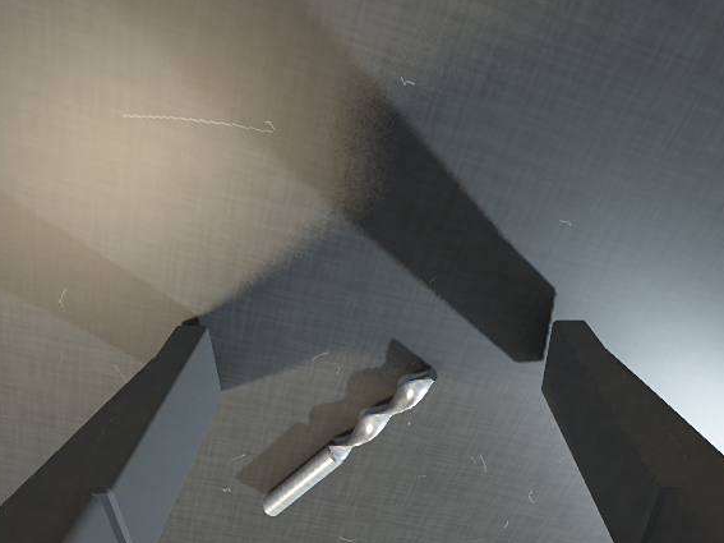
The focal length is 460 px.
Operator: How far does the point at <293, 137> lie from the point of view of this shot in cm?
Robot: ~8.2cm
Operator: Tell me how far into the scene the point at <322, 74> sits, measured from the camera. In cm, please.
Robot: ~7.8cm
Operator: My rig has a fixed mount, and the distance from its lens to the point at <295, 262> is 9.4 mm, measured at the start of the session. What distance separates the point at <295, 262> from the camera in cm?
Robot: Roughly 9.4cm. The 9.4 mm figure must have the wrong number or unit.
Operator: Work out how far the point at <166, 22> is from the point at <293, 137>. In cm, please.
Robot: ~2.6cm
